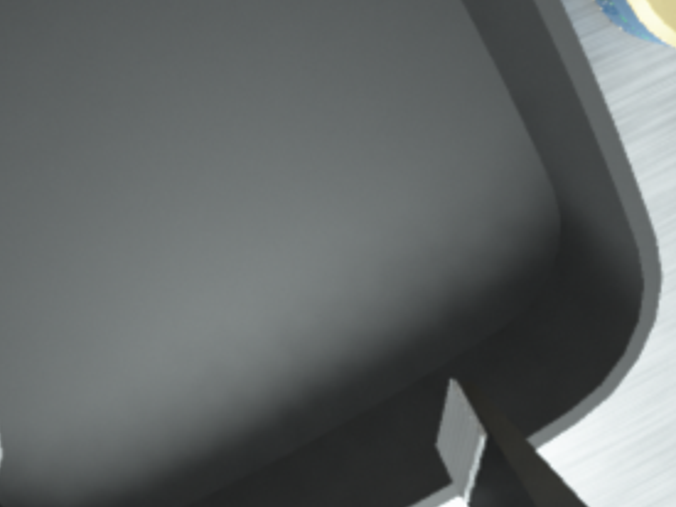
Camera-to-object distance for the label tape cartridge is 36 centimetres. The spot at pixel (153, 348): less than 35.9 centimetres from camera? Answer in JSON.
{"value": true}

